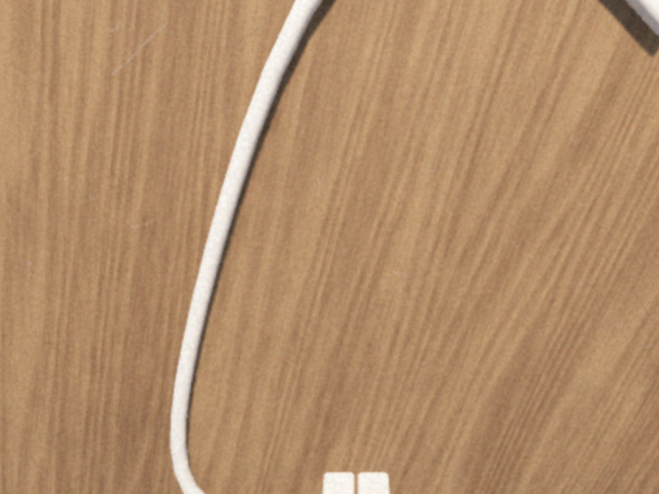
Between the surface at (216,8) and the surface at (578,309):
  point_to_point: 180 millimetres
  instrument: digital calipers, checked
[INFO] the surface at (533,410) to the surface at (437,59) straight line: 159 millimetres
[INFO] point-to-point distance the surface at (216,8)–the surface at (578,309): 180 millimetres
